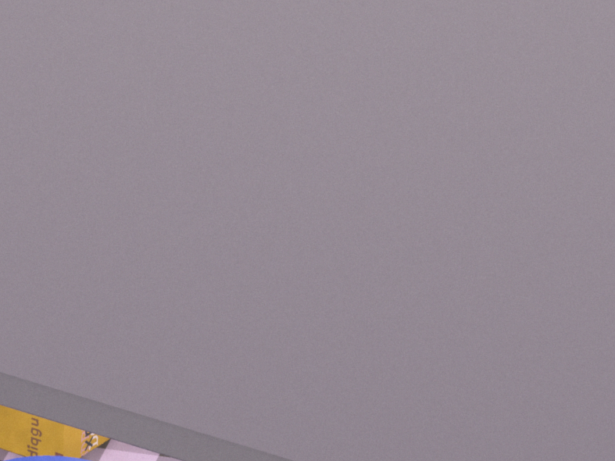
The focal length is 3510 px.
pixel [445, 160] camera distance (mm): 968
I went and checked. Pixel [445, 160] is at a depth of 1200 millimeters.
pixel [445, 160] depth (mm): 1200
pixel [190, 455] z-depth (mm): 1297
